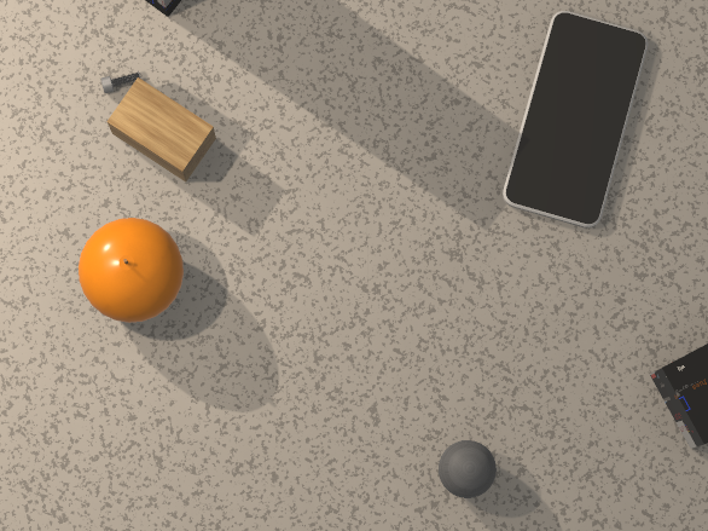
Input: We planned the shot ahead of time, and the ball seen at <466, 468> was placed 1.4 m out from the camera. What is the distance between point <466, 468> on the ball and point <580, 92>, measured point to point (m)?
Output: around 0.32 m
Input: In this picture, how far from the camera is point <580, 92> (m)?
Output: around 1.48 m
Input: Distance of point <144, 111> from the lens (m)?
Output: around 1.44 m
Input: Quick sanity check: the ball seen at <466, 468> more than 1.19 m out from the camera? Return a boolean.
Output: true
